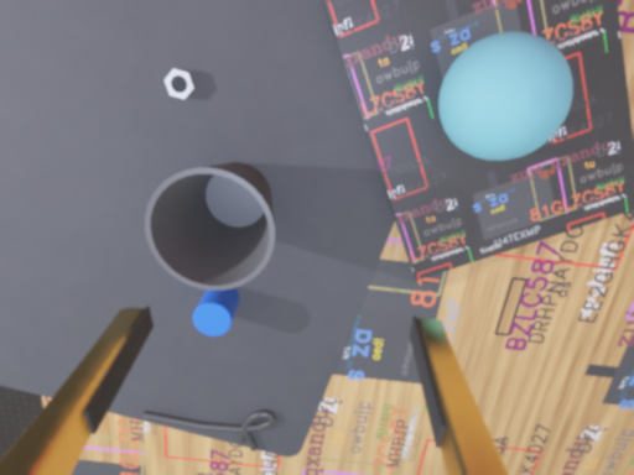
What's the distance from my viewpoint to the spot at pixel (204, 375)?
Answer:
13.7 inches
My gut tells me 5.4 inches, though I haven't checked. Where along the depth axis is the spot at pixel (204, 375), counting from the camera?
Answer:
13.7 inches
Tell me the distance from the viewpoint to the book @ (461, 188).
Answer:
11 inches
